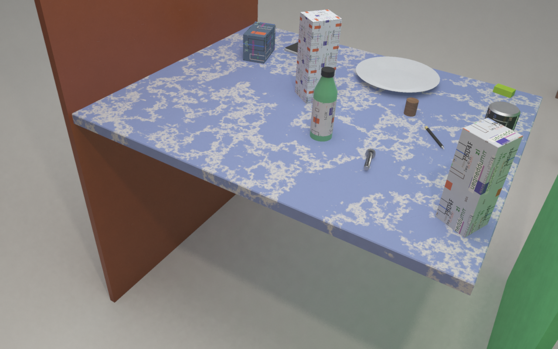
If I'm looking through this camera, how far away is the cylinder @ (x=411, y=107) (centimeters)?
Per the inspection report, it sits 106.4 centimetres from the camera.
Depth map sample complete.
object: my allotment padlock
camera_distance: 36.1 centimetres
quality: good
106.4 centimetres

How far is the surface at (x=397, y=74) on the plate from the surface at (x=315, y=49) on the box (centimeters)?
Around 31.3 centimetres

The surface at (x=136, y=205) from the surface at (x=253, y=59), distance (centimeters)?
Around 50.5 centimetres

